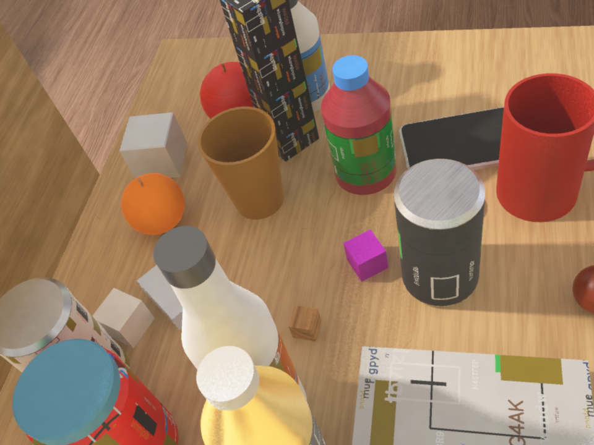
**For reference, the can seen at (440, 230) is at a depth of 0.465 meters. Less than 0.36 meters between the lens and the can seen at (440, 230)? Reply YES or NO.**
NO

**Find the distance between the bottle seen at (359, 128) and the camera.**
~0.571 meters

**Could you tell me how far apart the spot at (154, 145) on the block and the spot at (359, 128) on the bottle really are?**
~0.223 meters

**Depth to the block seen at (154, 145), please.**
~0.668 meters

